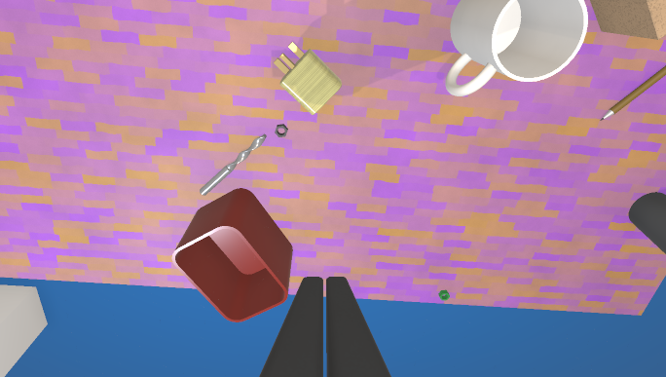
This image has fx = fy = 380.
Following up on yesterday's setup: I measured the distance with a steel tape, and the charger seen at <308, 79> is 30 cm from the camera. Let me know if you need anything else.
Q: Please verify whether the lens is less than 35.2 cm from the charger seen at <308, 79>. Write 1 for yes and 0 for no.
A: 1
